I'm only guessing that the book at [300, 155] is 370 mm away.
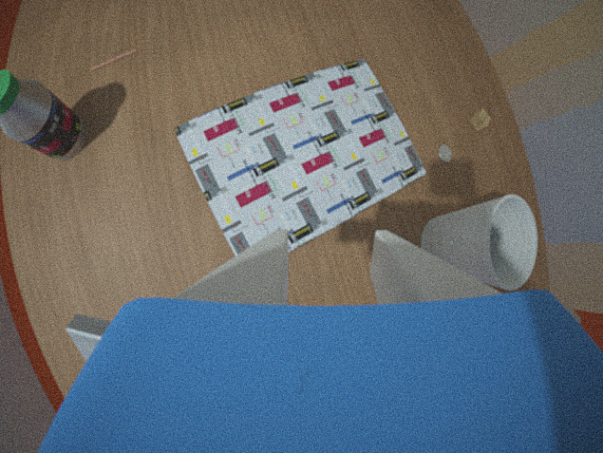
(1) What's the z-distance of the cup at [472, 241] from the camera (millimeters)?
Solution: The distance from the camera to the cup at [472, 241] is 213 mm.
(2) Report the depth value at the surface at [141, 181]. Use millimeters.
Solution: The distance between the lens and the surface at [141, 181] is 235 mm.
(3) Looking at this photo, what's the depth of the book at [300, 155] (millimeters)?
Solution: Along the camera's viewing axis, the book at [300, 155] is 262 mm out.
